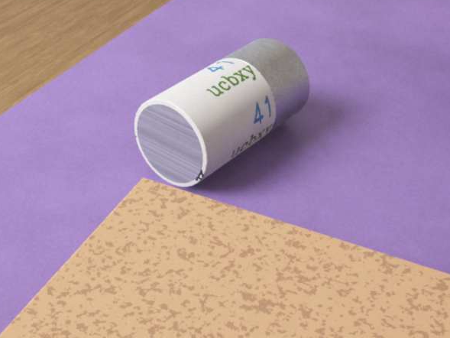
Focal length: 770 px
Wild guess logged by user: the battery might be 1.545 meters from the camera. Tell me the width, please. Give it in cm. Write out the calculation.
Depth ≈ 21.6 cm
Edges: (200, 71), (246, 148)
Apparent span = √((246 − 200)² + (148 − 71)²) = 90 px
Physical span = depth × apparent span ÷ focal length = 21.6 × 90 ÷ 770 = 2.5 cm
